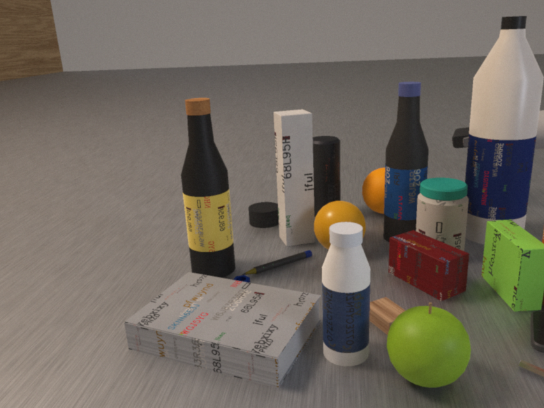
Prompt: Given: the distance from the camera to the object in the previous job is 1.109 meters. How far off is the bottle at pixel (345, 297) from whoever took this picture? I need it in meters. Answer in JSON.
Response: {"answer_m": 0.449}

